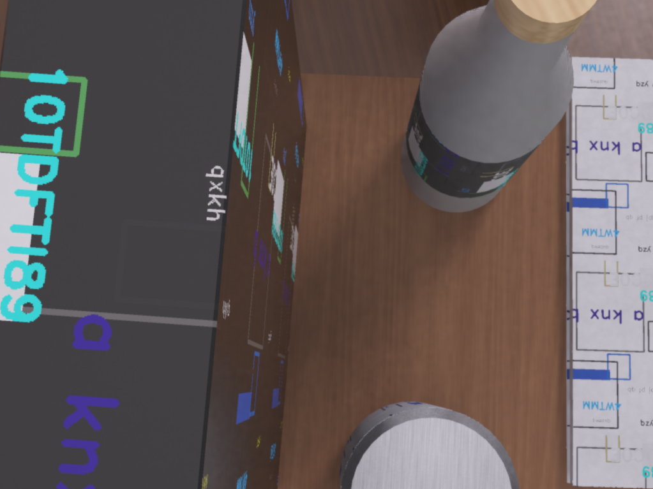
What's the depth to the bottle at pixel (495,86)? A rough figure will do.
Roughly 33 centimetres from the viewpoint.
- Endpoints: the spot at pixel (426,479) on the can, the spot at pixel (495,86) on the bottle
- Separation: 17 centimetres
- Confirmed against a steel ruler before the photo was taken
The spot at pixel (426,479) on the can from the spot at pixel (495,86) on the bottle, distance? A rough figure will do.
17 centimetres, going by the figure you gave.
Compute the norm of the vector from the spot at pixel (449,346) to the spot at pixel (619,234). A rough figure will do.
Straight line: 11 centimetres.
